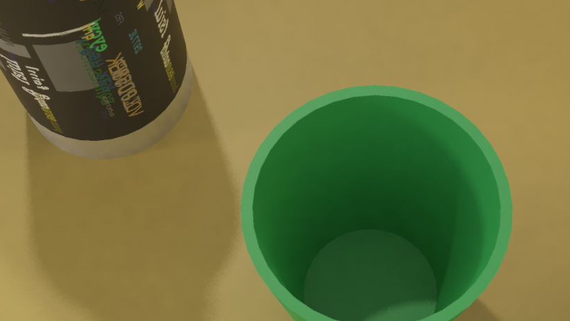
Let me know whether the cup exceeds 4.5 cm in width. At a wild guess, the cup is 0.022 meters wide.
yes
